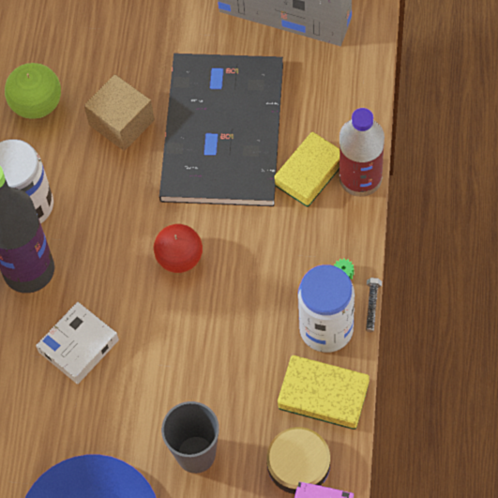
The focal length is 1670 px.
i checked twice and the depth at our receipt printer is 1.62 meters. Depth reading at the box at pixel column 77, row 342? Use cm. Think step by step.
Actual size ~ 8.8 cm
Opposite edges: (55, 366), (98, 319)
Size in pixels = sqrt((98 - 55)**2 + (366 - 319)**2) = 64 px
Distance from the camera = focal length * actual size / size in pixels = 1670 * 8.8 / 64 = 229.6 cm
